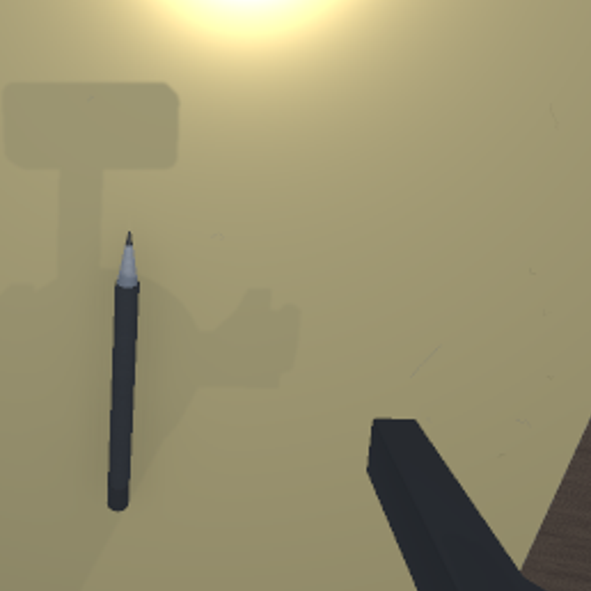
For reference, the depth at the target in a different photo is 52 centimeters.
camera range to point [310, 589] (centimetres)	33
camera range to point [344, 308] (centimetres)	26
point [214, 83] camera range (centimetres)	21
